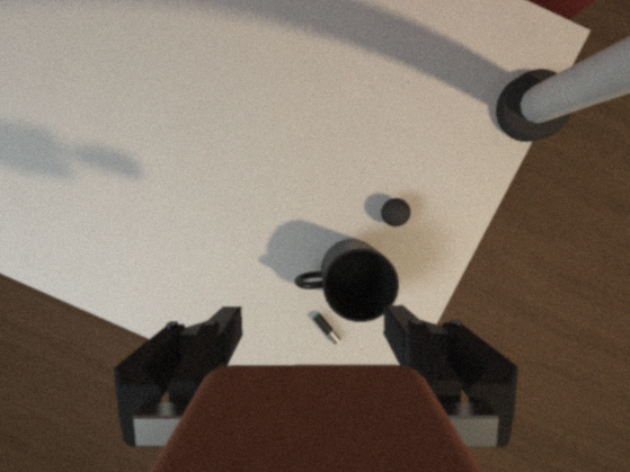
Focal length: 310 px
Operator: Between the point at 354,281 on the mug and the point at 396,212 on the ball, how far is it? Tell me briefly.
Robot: They're about 4.7 inches apart.
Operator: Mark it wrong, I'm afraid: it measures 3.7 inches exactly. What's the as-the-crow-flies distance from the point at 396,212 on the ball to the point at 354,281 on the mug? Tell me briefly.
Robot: 3.7 inches
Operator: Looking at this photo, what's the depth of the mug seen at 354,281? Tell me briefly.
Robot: The camera is 14.2 inches from the mug seen at 354,281.
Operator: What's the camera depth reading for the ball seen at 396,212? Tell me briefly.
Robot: The depth is 12.8 inches.
